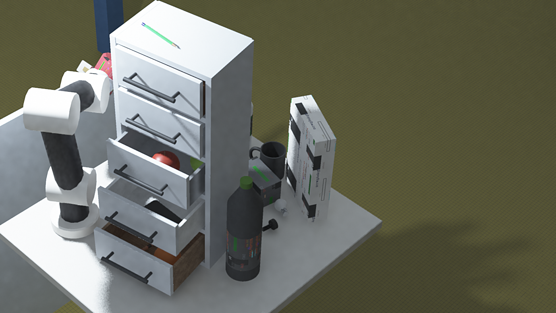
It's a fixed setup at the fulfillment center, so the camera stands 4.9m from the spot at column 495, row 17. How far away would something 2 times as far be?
9.8m

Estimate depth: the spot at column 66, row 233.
2.66m

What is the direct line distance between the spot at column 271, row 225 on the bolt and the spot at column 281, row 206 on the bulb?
0.07m

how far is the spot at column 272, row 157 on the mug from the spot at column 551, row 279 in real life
1.33m

